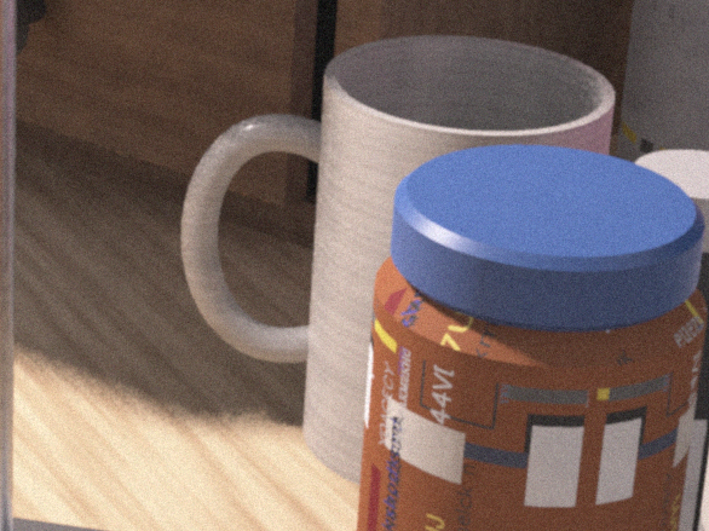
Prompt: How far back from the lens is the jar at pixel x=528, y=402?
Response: Measured from the camera, the jar at pixel x=528, y=402 is 0.45 metres away.

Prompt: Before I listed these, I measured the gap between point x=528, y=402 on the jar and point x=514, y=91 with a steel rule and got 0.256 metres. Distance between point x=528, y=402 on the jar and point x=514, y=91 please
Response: A straight line from point x=528, y=402 on the jar to point x=514, y=91 would be 0.256 metres long.

